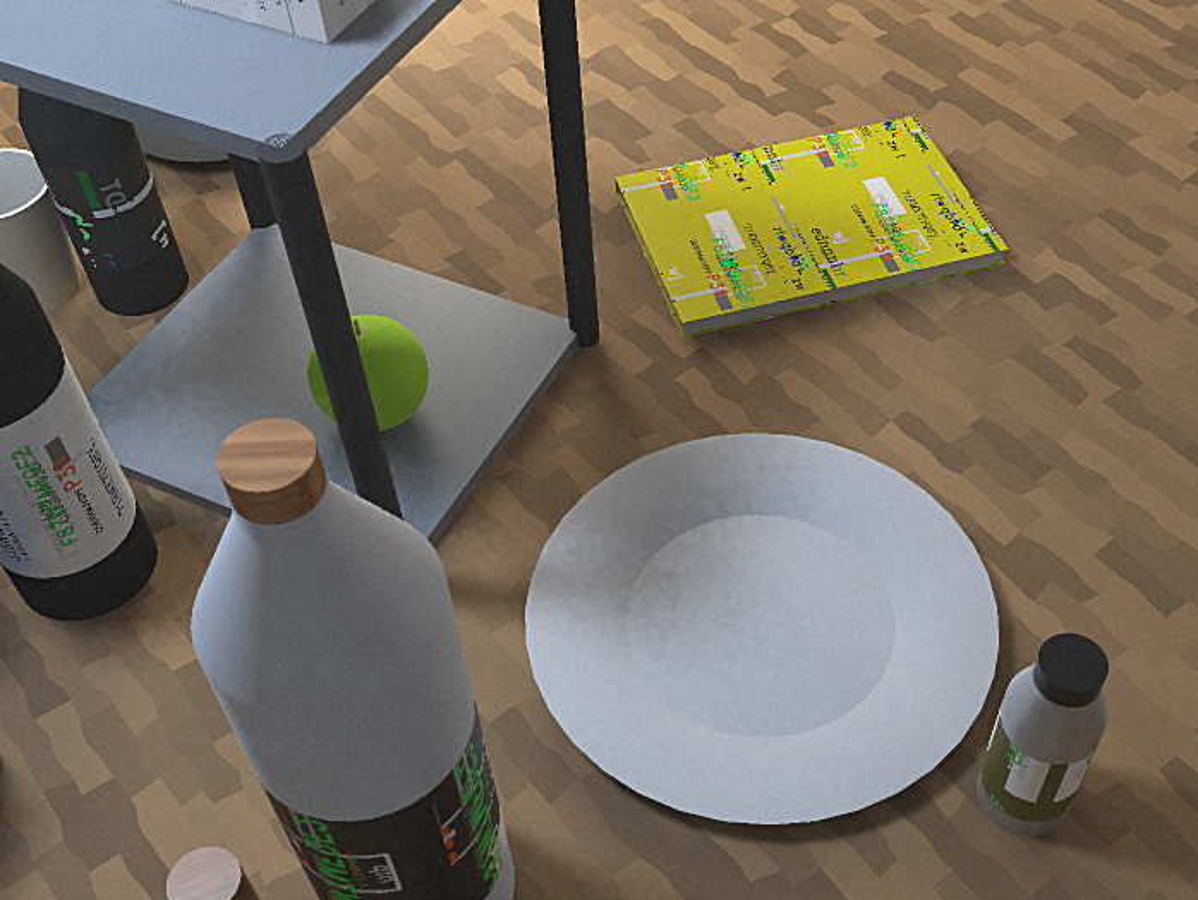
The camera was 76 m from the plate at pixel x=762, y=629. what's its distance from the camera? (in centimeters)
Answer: I think there's been a mix-up: it looks like 75.5 cm, not 76 m.
